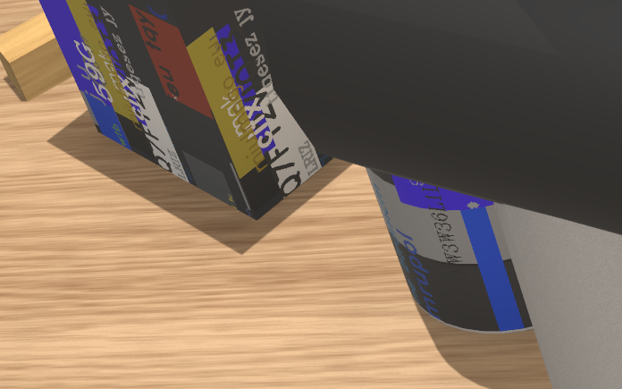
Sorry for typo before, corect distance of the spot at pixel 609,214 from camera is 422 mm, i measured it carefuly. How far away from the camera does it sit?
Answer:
422 mm
